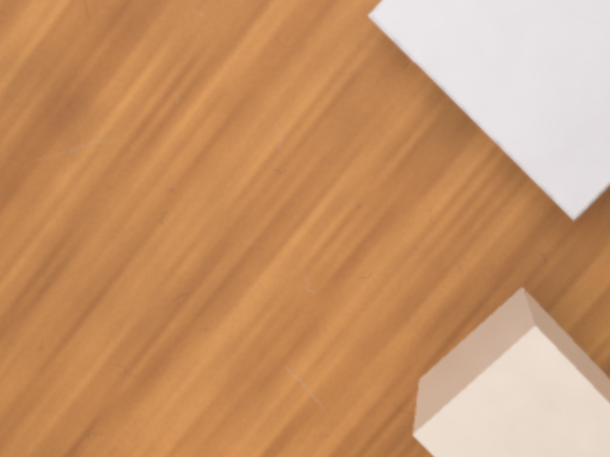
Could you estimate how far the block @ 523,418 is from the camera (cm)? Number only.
19.6
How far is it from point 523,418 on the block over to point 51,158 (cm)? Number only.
14
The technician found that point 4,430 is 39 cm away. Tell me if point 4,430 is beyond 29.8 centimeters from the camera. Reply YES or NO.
YES
